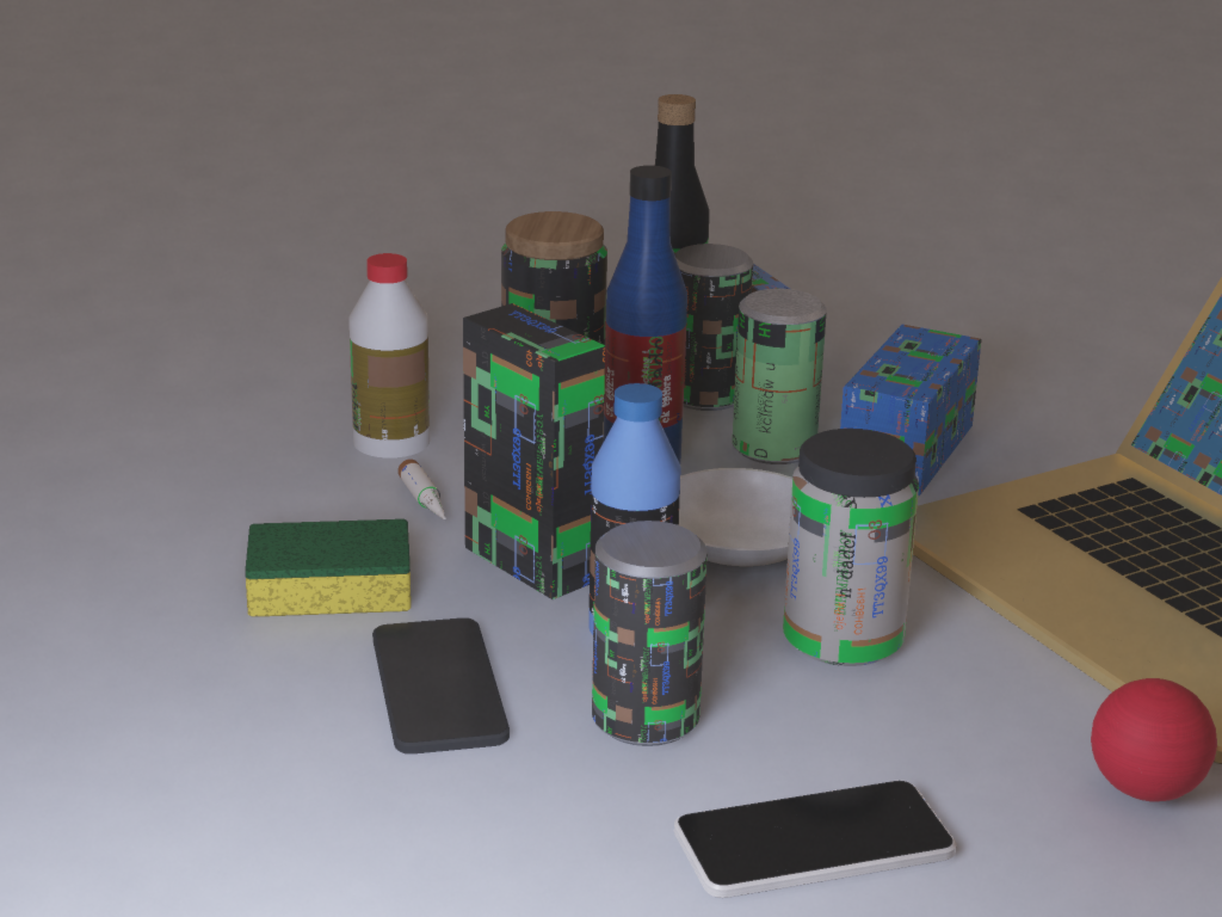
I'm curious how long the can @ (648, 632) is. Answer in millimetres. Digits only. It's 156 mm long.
156
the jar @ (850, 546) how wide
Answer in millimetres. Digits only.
90
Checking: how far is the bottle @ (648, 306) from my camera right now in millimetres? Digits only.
1778
